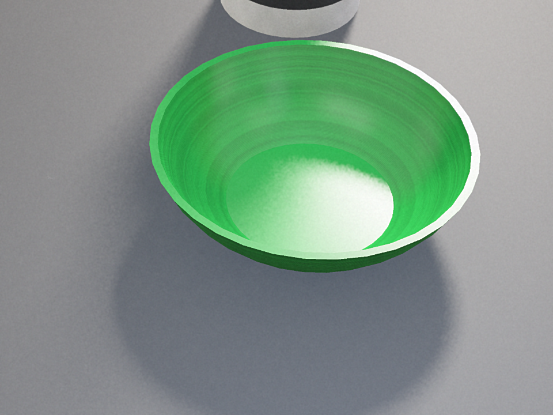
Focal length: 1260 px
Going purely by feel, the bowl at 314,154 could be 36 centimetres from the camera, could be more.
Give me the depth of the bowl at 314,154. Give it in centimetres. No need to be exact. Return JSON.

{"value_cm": 50}

